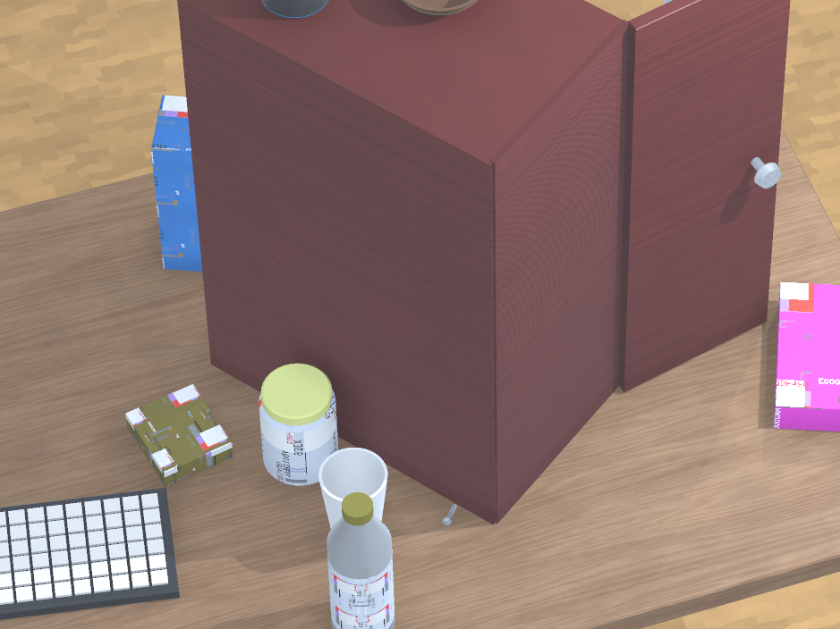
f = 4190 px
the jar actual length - 13cm
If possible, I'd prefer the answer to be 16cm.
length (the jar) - 13cm
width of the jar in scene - 8cm
